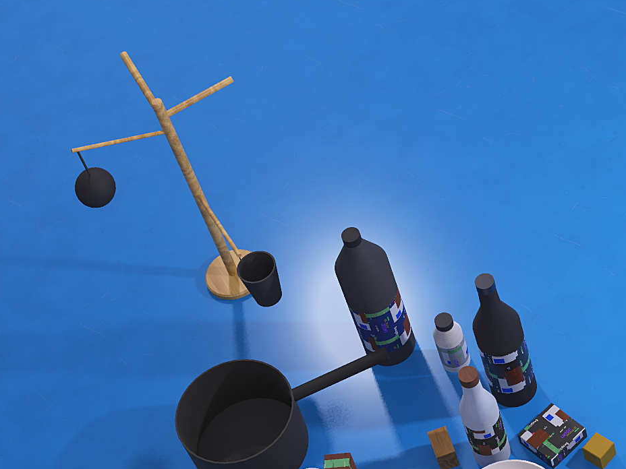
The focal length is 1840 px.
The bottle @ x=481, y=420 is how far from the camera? Depth: 2.84 metres.
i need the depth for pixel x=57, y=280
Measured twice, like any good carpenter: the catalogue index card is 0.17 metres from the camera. I'd say 3.41 metres.
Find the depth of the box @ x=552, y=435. It's 2.93 metres away.
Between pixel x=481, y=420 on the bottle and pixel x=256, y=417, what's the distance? About 0.45 metres.
